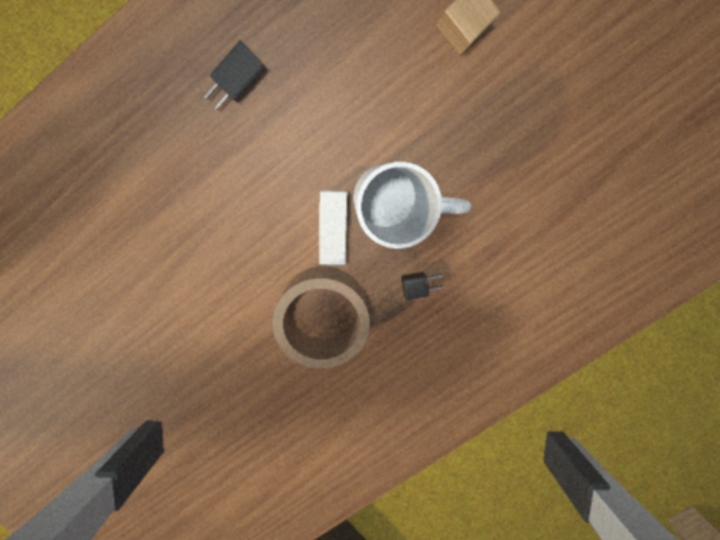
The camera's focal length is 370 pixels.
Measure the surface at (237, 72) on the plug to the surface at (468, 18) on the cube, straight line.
about 21 cm
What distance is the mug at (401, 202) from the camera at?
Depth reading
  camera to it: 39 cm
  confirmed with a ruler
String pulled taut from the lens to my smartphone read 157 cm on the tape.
39 cm
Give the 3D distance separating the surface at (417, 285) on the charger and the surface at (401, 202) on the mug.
about 9 cm
